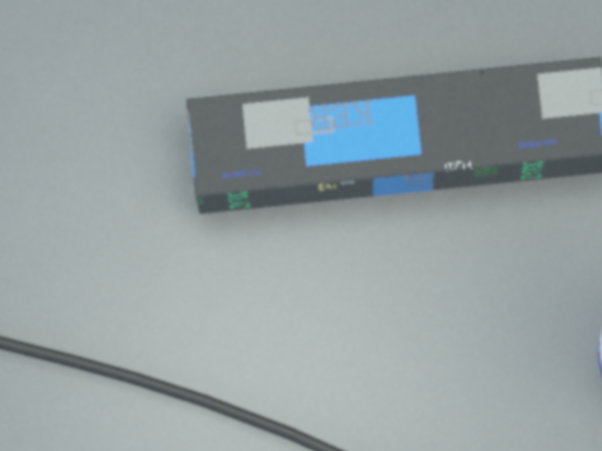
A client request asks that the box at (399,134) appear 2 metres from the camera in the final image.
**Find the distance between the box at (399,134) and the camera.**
1.64 metres

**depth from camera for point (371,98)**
1.64 metres

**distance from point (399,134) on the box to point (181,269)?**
0.12 metres

